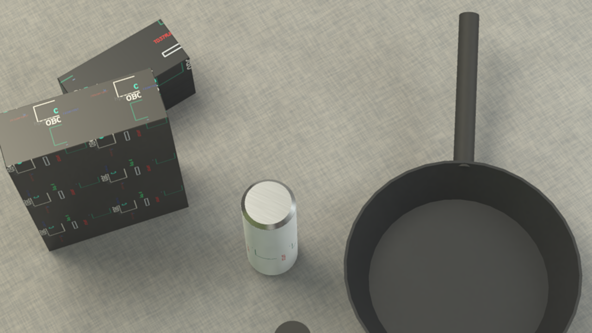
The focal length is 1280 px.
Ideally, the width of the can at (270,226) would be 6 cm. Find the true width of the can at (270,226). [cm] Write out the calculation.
Depth ≈ 124.7 cm
Edges: (244, 228), (296, 226)
Apparent size = √((296 − 244)² + (228 − 226)²) = 52 px
Actual size = depth × apparent size / focal length = 124.7 × 52 / 1280 = 5.1 cm
